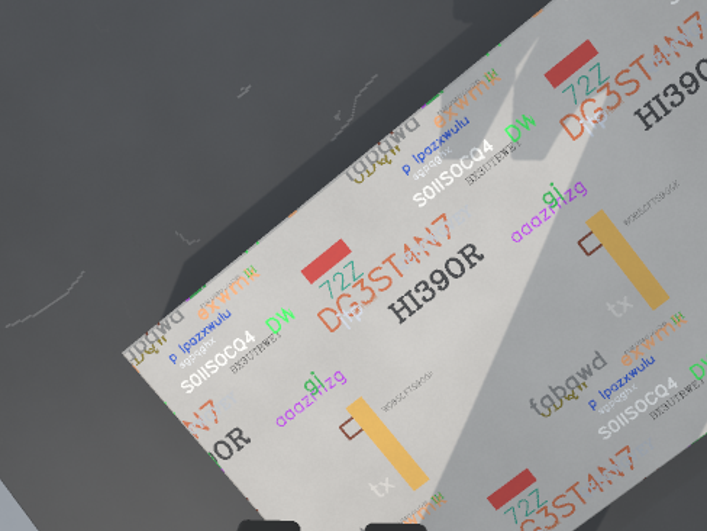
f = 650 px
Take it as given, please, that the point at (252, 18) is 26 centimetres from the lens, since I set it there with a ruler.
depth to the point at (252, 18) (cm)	26
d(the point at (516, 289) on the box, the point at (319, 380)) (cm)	7.7
